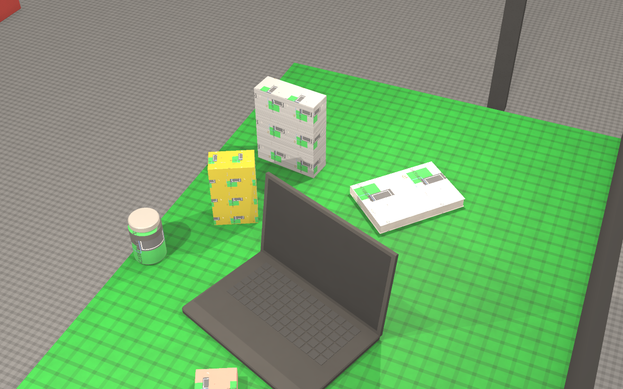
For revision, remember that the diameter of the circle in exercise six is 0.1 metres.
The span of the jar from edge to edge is 0.07 metres.
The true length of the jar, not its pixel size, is 0.12 metres.
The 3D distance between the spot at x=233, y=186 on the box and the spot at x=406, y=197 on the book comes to 0.4 metres.
